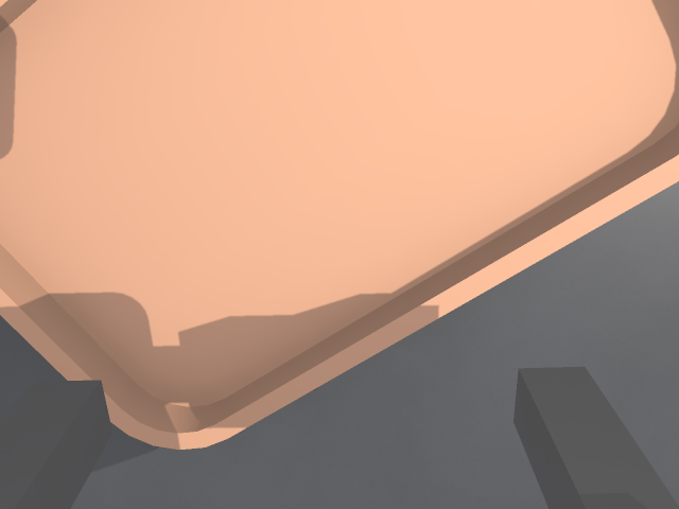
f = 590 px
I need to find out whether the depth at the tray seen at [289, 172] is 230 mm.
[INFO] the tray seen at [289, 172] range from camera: 170 mm
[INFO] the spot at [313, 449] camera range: 212 mm
